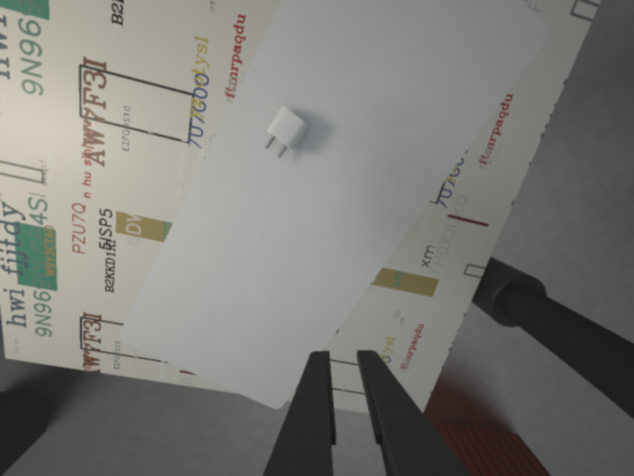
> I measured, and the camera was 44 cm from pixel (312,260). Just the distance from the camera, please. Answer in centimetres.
44 cm
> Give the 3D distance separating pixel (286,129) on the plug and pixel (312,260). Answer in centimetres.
21.3 cm
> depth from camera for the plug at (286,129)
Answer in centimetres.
35.8 cm
